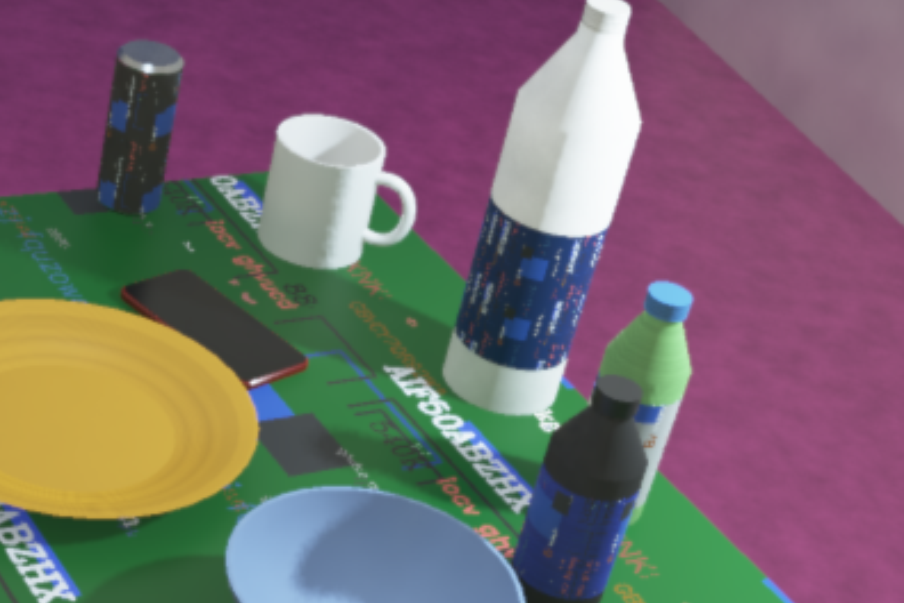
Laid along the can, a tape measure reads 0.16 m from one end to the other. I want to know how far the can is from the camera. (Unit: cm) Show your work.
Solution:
Physical size ≈ 16.0 cm (as stated)
Opposite edges: (126, 213), (152, 41)
Apparent size = √((152 - 126)² + (213 - 41)²) = 174 px
Focal length ≈ 2120 px
Distance = focal length · physical size / apparent size = 2120 · 16.0 / 174 = 194.9 cm
